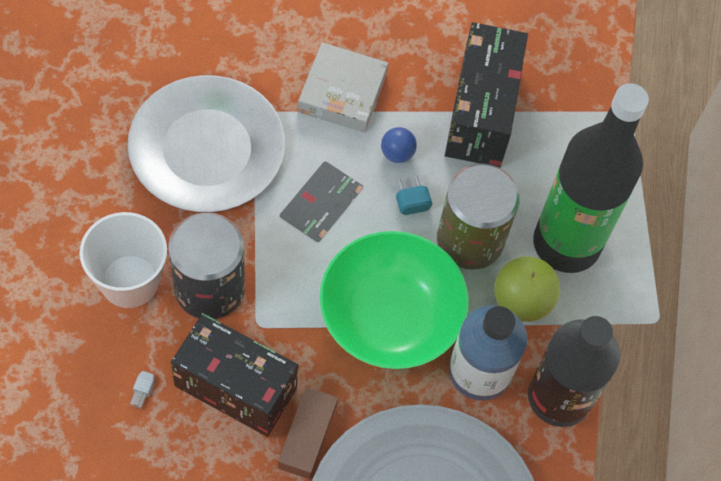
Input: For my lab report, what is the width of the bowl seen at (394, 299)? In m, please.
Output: About 0.15 metres.
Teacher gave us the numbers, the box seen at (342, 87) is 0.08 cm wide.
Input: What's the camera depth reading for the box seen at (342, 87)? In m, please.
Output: About 1.59 metres.
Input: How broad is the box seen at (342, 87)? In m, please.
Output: It looks closer to 0.08 metres, so I'd double-check that 0.08 cm.
